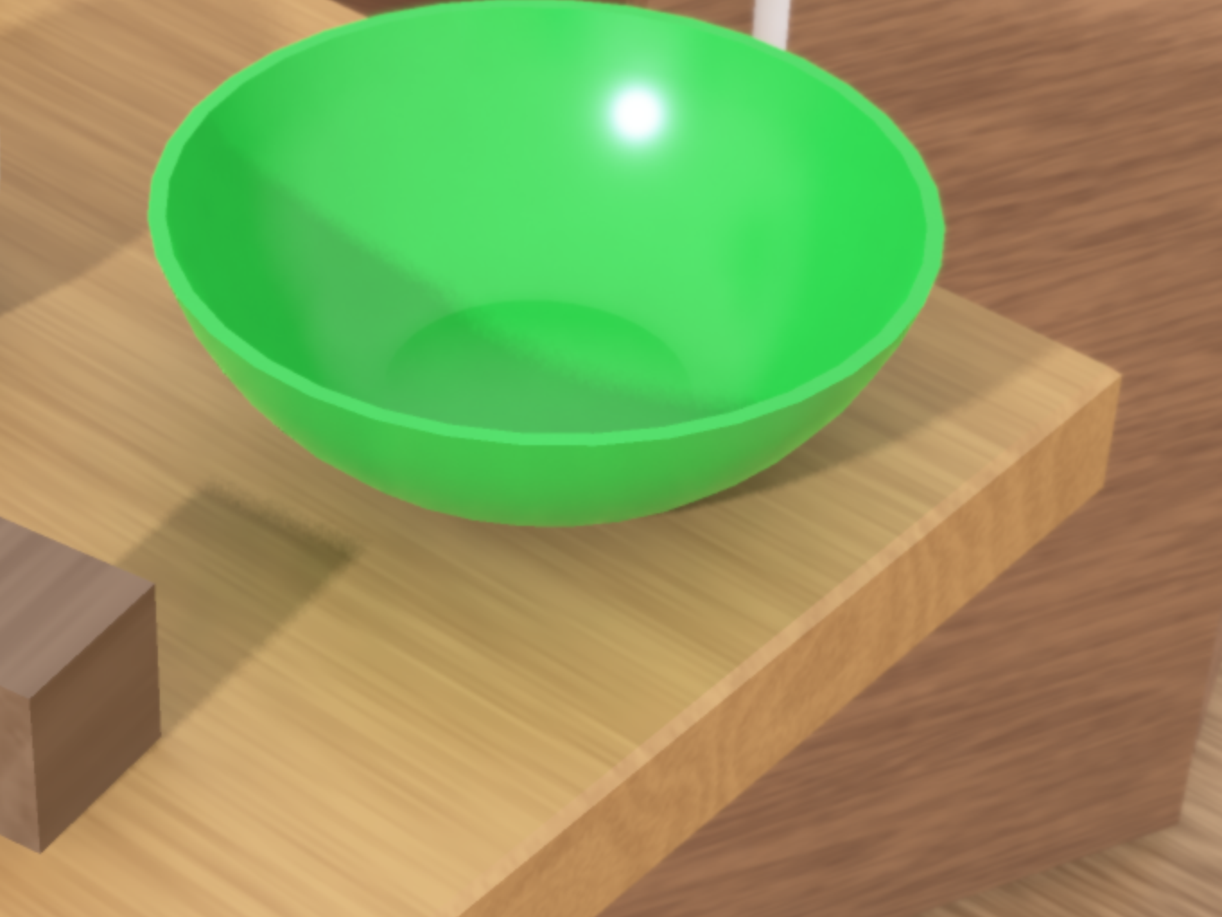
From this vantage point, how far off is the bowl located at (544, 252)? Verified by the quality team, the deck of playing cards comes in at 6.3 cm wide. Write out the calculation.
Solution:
True span ≈ 13.0 cm
Edge pixels: (158, 262), (939, 262)
Apparent span = 939 - 158 = 781 px
Focal length ≈ 3610 px
Depth = focal length · true span / apparent span = 3610 · 13.0 / 781 = 60.1 cm
